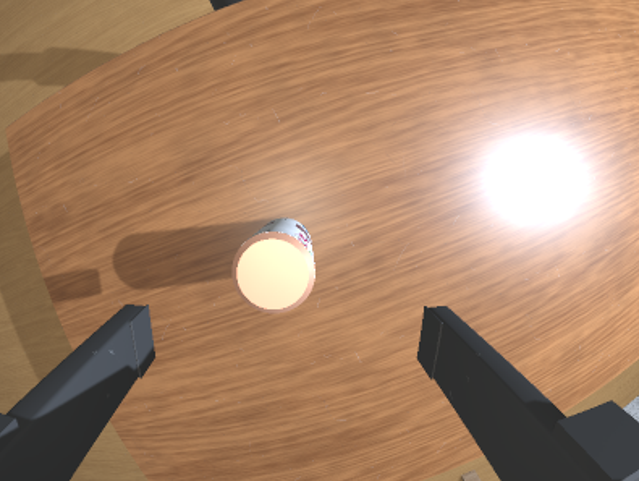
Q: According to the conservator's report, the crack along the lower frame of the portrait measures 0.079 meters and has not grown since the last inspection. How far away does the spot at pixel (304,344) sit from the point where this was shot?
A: 0.364 meters
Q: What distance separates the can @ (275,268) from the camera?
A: 0.216 meters
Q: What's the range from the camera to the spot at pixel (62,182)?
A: 0.328 meters
